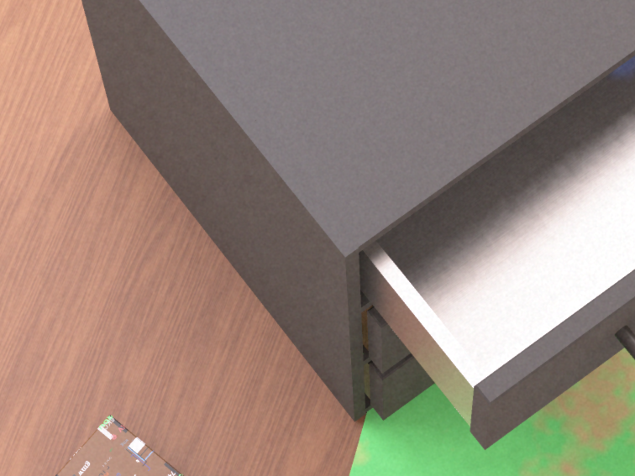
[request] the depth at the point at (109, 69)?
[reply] Roughly 1.51 metres.
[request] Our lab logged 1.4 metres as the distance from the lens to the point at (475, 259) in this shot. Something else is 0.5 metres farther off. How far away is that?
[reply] 1.9 metres.
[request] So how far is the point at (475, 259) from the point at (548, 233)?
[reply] Roughly 0.04 metres.
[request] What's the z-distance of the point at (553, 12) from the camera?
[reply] Roughly 1.35 metres.
